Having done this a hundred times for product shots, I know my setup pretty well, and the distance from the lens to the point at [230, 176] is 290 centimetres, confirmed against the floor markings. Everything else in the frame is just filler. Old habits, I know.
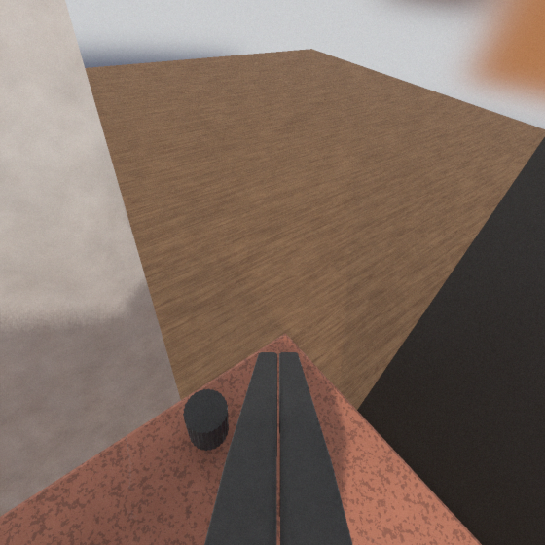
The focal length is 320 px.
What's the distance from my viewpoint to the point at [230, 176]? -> Seen from the camera, the point at [230, 176] lies at a depth of 290 centimetres.
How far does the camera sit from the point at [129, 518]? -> The distance from the camera to the point at [129, 518] is 16.2 centimetres.
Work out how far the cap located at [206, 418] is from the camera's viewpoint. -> The cap located at [206, 418] is at a depth of 17 centimetres.
